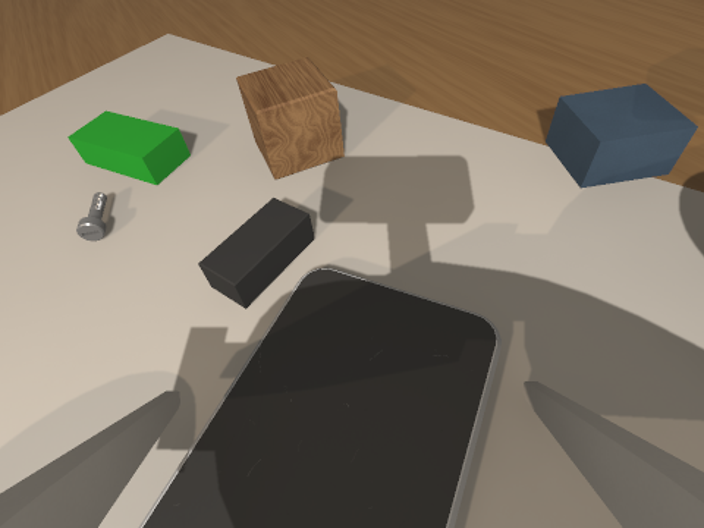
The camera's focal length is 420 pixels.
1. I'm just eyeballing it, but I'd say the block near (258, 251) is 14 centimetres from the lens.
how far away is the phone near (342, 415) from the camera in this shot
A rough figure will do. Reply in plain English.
That's 13 centimetres.
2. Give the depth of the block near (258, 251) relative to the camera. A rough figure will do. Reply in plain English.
Close to 16 centimetres.
